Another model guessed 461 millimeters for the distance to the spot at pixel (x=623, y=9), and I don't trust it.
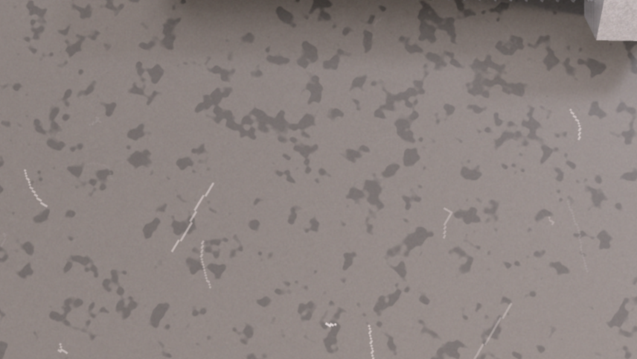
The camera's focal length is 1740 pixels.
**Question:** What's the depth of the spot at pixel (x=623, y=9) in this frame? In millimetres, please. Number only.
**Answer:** 347

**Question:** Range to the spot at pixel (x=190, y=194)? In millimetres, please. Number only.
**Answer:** 365

